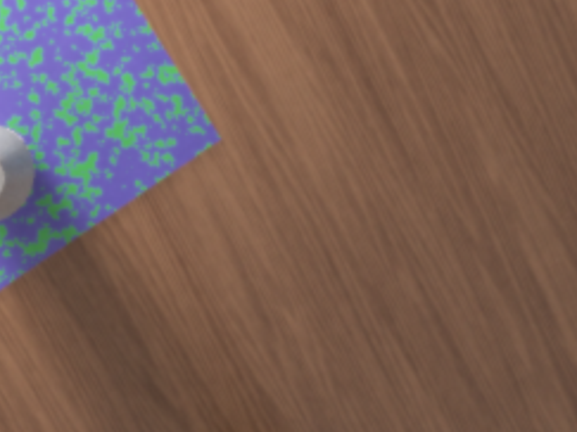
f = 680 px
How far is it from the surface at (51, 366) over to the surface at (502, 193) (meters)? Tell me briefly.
Around 0.449 m.
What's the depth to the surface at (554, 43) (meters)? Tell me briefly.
Looks like 0.705 m.
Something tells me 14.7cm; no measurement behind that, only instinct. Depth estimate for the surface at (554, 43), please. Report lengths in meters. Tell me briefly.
About 0.705 m from the camera.
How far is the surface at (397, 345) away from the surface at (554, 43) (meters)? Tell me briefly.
Close to 0.329 m.
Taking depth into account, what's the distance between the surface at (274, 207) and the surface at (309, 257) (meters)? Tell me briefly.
About 0.057 m.
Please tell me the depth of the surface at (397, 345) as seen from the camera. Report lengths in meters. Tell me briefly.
Roughly 0.676 m from the viewpoint.
